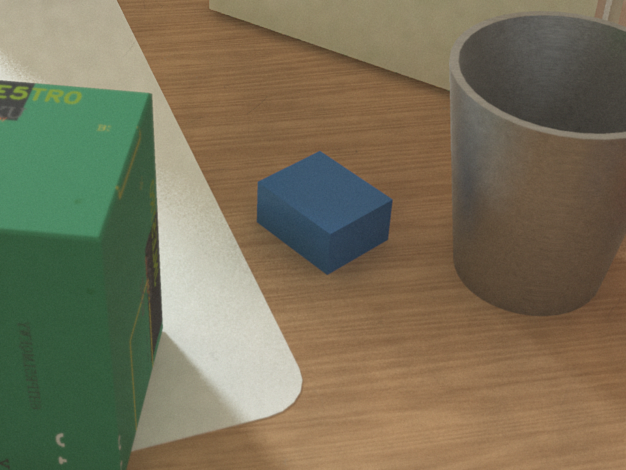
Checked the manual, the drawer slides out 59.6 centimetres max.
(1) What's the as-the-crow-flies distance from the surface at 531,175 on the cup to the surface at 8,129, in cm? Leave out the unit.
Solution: 16
